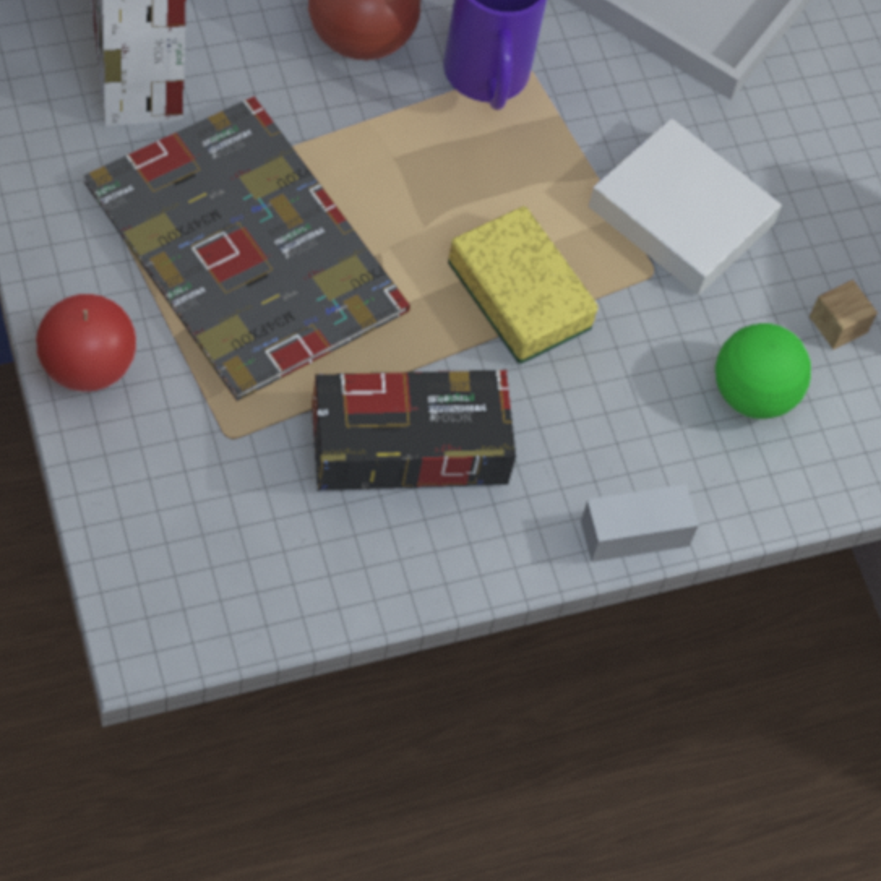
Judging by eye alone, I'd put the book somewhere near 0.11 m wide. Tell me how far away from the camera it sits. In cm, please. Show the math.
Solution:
Physical span ≈ 14.2 cm
Endpoints: (165, 299), (323, 189)
Apparent span = √((323 − 165)² + (299 − 189)²) = 193 px
Focal length ≈ 2500 px
Depth = focal length × physical span / apparent span = 2500 × 14.2 / 193 = 183.9 cm
